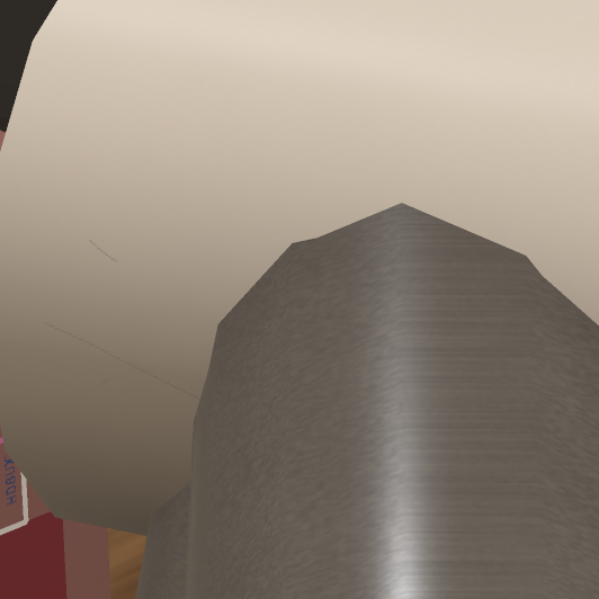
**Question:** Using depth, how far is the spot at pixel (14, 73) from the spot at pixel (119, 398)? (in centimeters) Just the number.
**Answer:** 76.8

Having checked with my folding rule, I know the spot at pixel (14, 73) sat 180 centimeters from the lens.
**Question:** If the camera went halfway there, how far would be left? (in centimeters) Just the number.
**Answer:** 90

